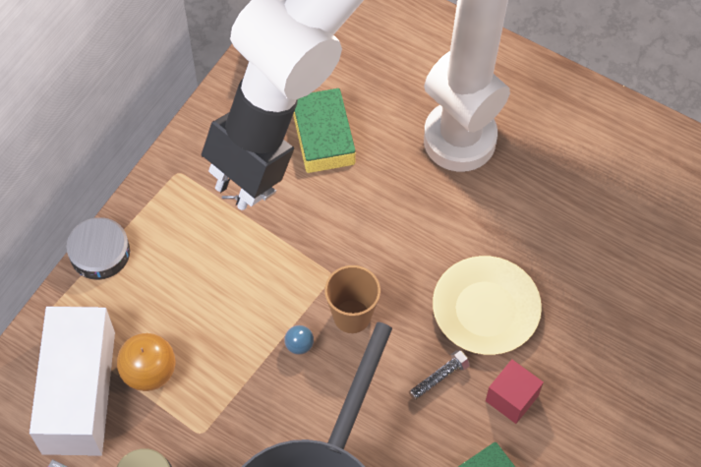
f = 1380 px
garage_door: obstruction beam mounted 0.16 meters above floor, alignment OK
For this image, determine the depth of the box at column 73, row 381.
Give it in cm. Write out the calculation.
Actual span ≈ 9.5 cm
Edge pixels: (37, 377), (108, 384)
Apparent span = sqrt((108 - 37)^2 + (384 - 377)^2) = 71 px
Depth = focal length * actual span / apparent span = 1380 * 9.5 / 71 = 184.6 cm
